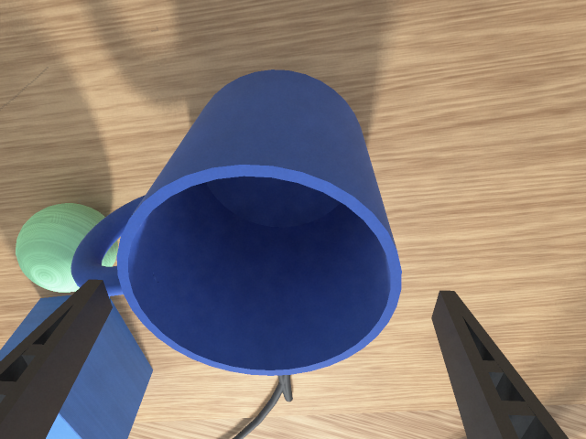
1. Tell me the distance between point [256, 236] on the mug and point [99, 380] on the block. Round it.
Around 13 cm.
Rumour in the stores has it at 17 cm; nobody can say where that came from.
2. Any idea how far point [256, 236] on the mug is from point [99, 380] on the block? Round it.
Around 13 cm.
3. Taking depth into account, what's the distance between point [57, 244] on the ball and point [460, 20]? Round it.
Around 19 cm.
